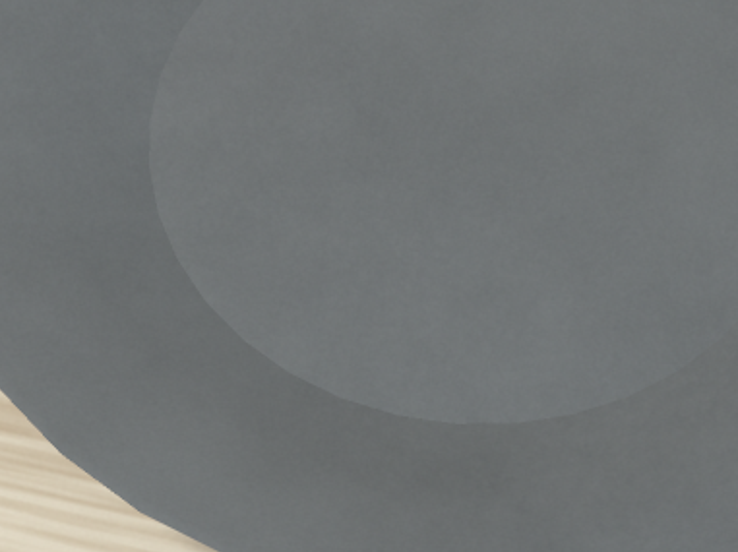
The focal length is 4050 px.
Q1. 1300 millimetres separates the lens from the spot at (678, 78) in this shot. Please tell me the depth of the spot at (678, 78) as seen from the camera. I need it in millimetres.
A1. 1300 millimetres

